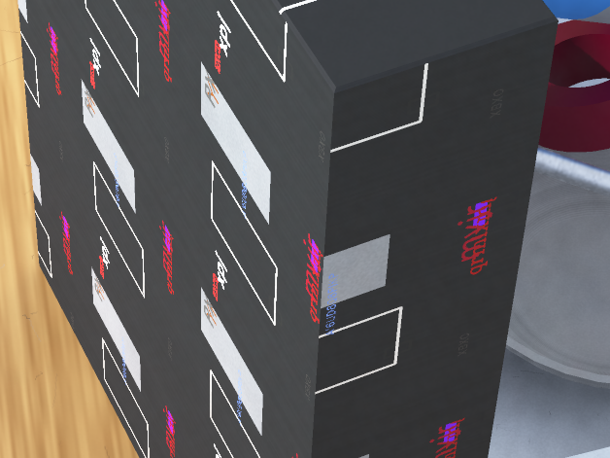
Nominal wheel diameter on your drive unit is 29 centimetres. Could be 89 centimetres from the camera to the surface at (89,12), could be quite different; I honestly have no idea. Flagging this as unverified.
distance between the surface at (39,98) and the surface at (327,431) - 20 centimetres
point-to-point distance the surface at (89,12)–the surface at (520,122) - 16 centimetres
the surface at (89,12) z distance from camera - 62 centimetres
